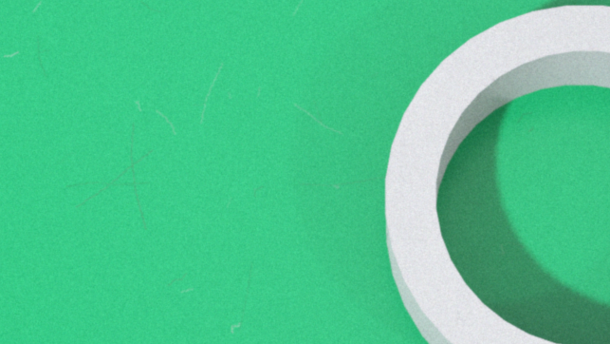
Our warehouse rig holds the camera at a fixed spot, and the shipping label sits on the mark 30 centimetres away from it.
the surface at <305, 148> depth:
52.7 centimetres
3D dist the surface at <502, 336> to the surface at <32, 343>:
11.9 centimetres
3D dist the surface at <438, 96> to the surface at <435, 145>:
1.3 centimetres
